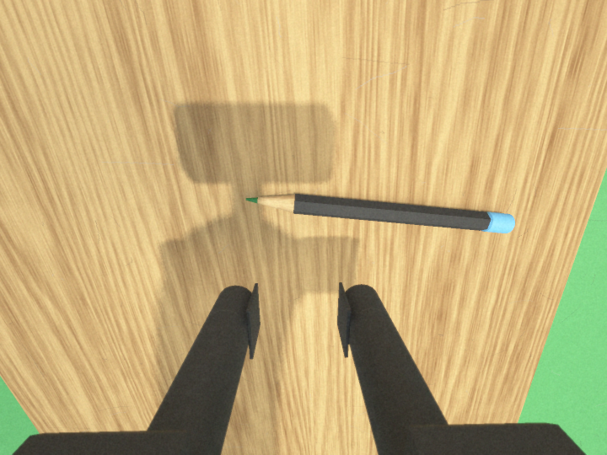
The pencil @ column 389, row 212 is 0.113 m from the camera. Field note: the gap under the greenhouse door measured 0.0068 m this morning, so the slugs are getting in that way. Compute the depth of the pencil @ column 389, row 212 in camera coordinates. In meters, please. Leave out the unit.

0.113

